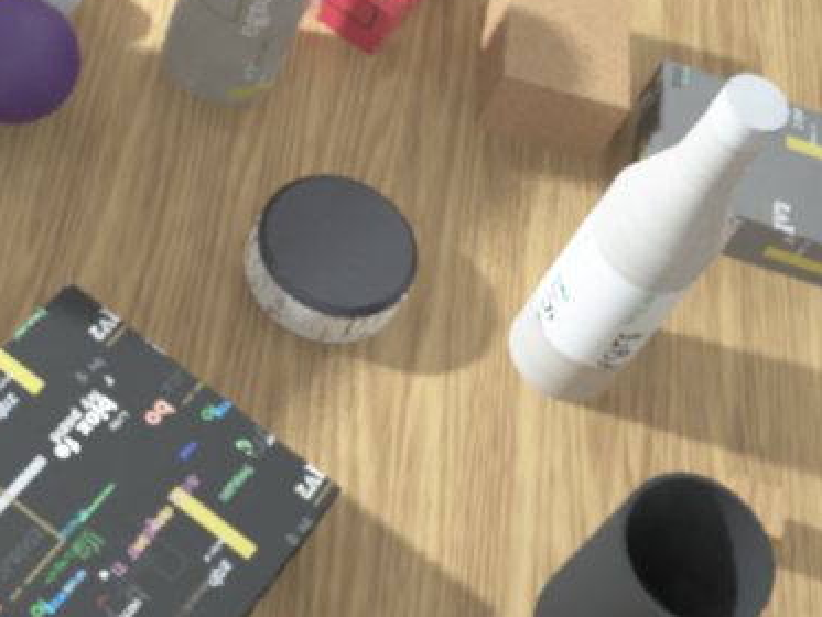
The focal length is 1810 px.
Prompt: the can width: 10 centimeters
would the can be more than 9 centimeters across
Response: Yes.

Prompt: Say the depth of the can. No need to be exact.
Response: 111 centimeters.

